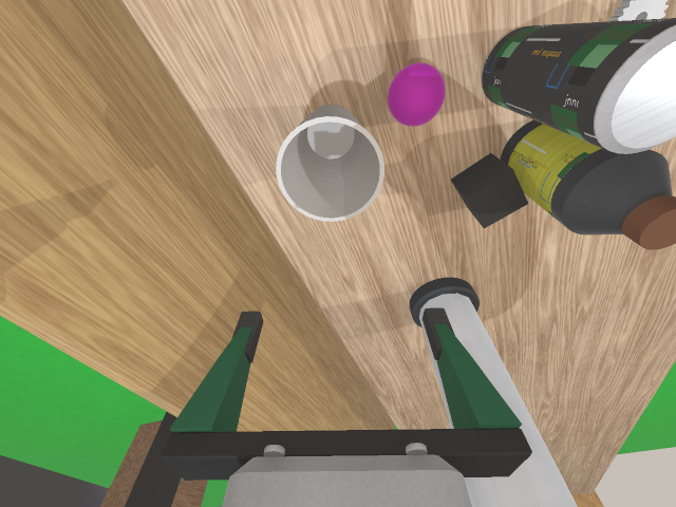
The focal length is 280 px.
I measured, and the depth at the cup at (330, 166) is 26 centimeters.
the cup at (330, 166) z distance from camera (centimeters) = 26
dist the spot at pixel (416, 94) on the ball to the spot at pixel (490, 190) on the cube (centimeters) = 11
